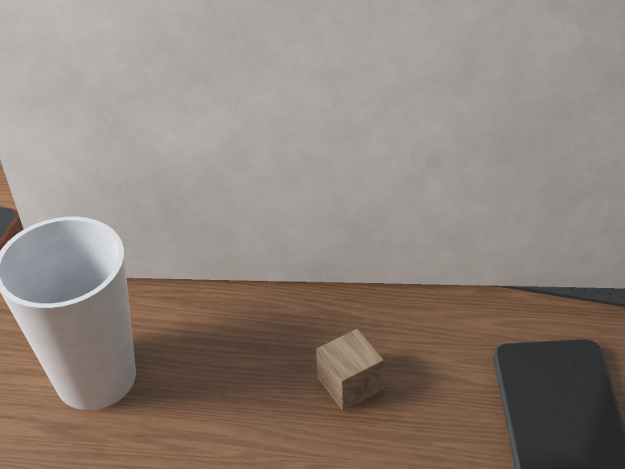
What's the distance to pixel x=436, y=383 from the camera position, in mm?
616 mm.

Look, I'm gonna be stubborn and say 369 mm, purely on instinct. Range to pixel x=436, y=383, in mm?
616 mm.

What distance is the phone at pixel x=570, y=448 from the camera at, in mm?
568 mm.

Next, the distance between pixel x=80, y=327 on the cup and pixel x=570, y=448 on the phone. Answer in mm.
285 mm.

